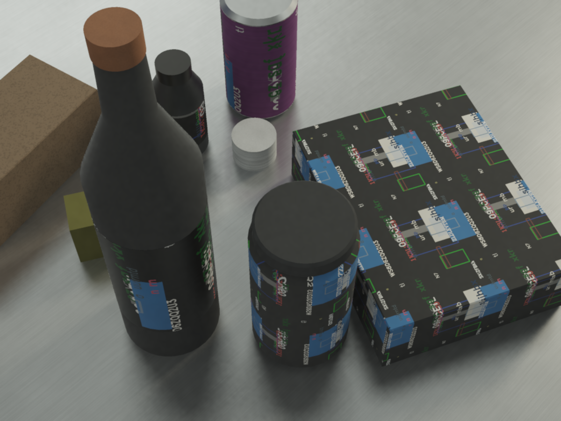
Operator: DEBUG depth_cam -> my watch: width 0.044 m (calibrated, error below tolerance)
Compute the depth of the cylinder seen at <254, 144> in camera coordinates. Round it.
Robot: About 0.75 m
